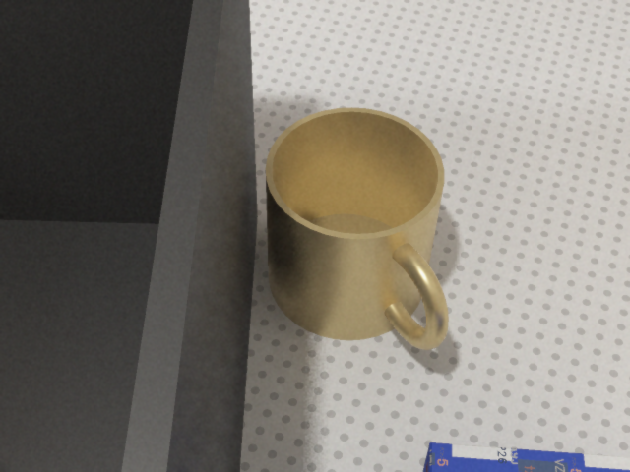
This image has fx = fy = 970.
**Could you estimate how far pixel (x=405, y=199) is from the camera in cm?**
The depth is 50cm.

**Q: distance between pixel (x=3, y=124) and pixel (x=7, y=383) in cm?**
approx 12.4cm

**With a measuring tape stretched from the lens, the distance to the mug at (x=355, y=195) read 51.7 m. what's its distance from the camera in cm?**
I think there's been a mix-up: it looks like 51.7cm, not 51.7 m.

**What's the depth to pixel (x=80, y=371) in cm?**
Looks like 46.5cm.

